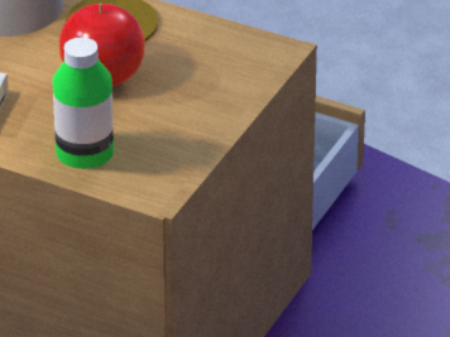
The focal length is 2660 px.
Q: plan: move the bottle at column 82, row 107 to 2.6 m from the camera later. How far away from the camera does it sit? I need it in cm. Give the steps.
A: True size: about 12.5 cm
Opposite edges: (80, 38), (85, 168)
Apparent size = sqrt((85 - 80)^2 + (168 - 38)^2) = 130 px
Distance = focal length * true size / apparent size = 2660 * 12.5 / 130 = 255.8 cm
